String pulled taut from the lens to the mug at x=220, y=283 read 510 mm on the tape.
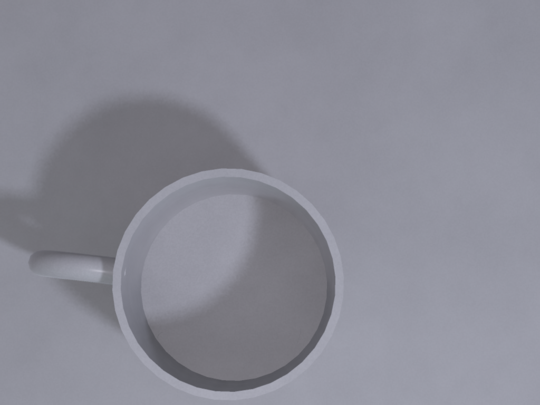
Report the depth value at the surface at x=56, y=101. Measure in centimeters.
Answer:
52 centimetres
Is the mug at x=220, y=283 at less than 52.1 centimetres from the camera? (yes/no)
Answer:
yes
